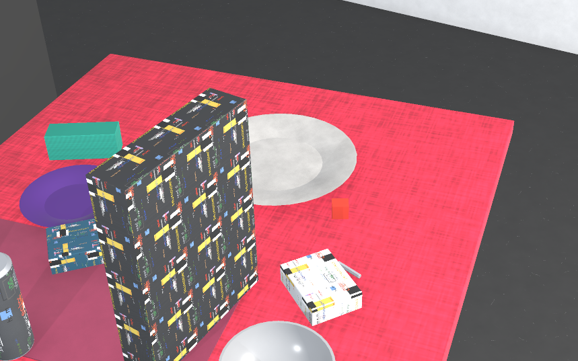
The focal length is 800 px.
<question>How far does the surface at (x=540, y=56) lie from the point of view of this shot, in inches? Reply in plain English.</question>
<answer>Approximately 124.7 inches.</answer>
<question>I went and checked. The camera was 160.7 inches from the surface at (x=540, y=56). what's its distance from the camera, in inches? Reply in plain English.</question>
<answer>No need to estimate: it's 160.7 inches.</answer>
